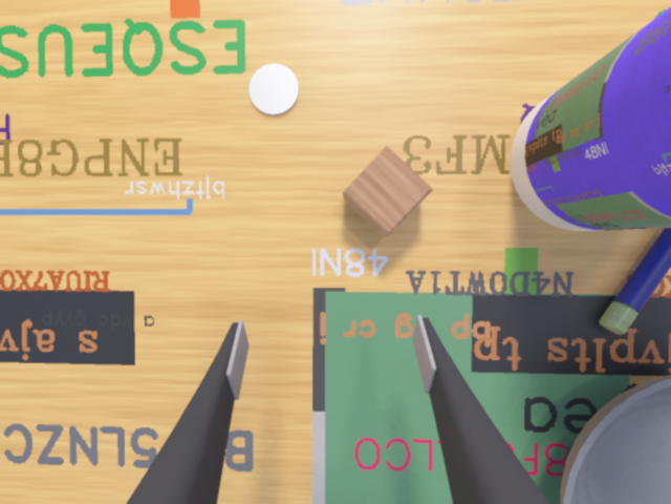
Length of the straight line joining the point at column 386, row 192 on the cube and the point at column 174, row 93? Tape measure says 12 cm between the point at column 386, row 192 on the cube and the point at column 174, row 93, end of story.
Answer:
12 cm, going by the figure you gave.
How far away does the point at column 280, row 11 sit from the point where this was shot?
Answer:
17.5 cm.
